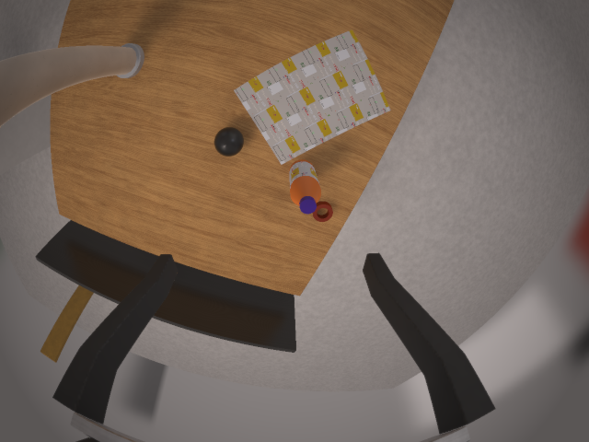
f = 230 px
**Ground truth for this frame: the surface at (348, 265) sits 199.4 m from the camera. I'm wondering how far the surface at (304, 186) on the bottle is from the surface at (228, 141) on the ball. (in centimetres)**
18.4 cm.

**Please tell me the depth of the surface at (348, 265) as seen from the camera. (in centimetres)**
It looks closer to 199.4 cm, so I'd double-check that 199.4 m.

